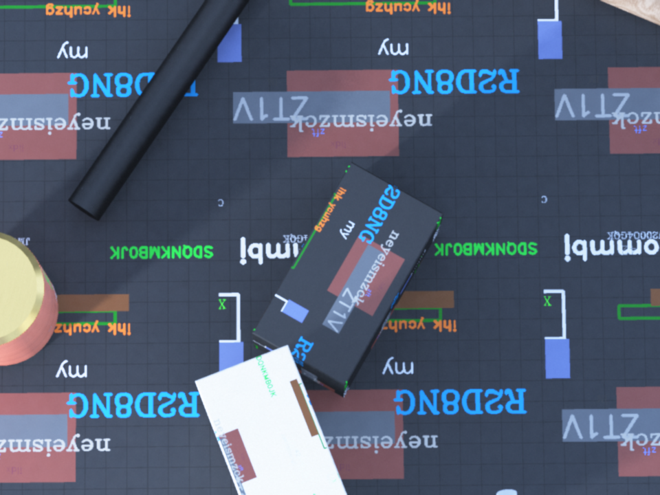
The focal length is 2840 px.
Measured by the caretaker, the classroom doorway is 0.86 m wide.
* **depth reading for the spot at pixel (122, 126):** 1.89 m
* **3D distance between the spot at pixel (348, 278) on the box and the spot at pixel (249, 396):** 0.17 m
